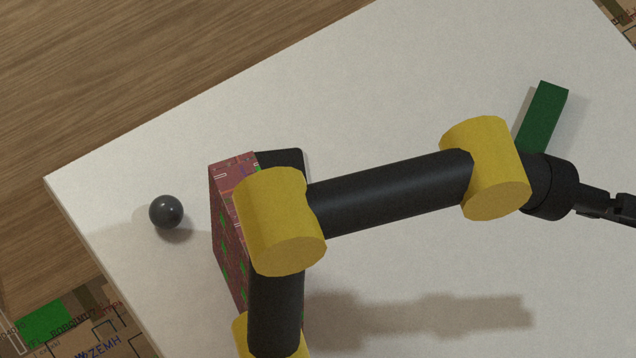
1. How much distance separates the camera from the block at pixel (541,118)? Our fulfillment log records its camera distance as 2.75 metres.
2.75 metres.
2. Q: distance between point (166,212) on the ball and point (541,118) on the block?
0.51 metres.
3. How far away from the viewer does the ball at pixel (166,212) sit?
2.65 metres.
